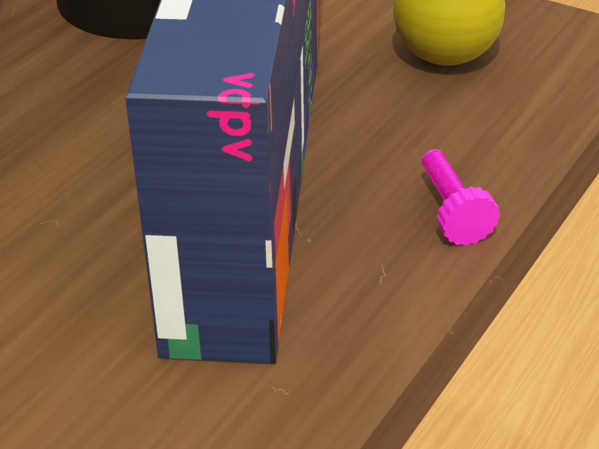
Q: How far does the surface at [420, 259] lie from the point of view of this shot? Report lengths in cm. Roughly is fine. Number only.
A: 38
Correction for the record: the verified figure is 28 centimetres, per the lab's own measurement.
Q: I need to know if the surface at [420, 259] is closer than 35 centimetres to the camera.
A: yes
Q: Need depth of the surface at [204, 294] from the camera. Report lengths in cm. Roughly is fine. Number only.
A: 24
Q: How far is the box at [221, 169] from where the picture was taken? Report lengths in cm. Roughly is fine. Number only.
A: 22
